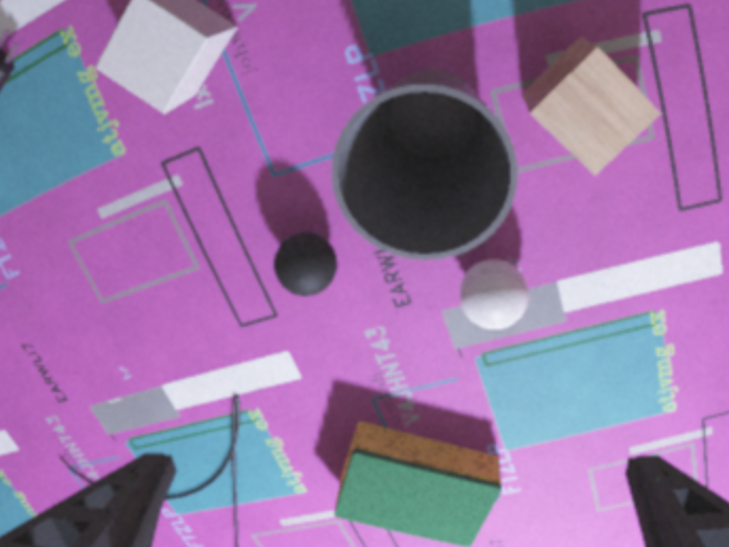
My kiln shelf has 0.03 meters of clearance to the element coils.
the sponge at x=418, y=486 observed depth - 0.465 meters.
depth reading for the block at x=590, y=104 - 0.318 meters.
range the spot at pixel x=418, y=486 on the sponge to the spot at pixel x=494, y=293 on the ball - 0.169 meters.
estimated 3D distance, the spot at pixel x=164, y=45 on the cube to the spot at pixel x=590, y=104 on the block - 0.222 meters.
